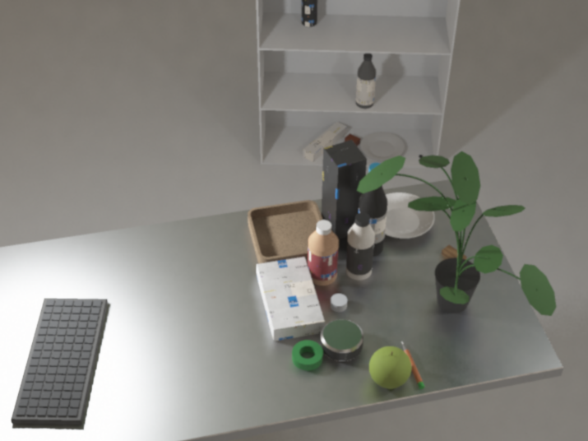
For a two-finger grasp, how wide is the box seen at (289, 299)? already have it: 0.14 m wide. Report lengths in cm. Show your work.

Real span ~ 14.0 cm (your figure)
Answer: 14.0 cm
